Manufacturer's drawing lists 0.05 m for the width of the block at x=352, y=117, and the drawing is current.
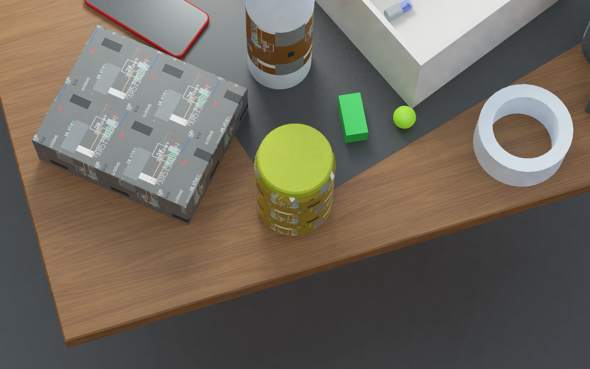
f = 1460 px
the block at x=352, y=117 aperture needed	0.05 m.
